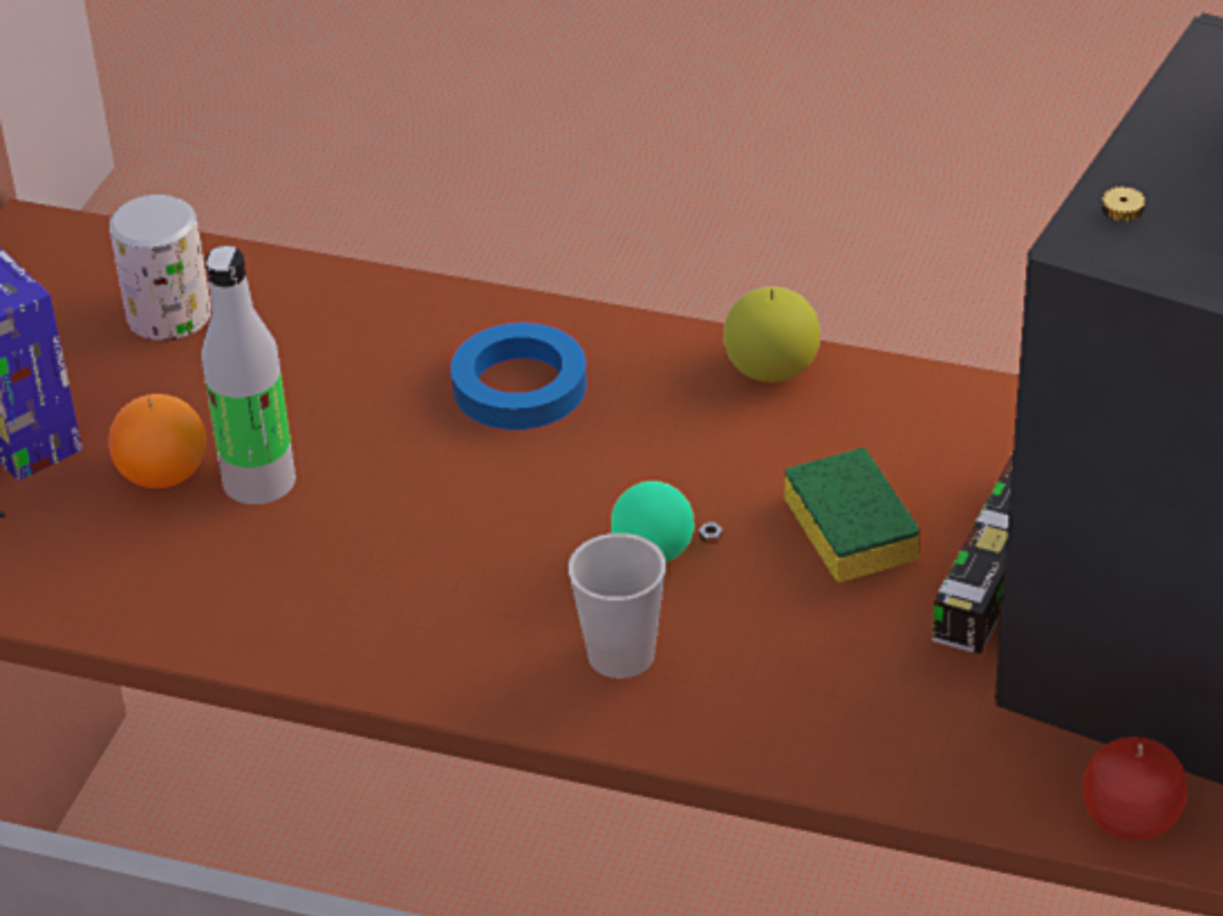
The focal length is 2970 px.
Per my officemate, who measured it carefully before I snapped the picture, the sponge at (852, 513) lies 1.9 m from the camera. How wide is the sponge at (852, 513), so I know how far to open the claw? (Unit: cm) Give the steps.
Distance ≈ 190.0 cm (your figure)
Edge pixels: (812, 538), (892, 488)
Size in pixels = √((892 − 812)² + (538 − 488)²) = 94 px
Physical size = distance × size in pixels ÷ focal length = 190.0 × 94 ÷ 2970 = 6.0 cm
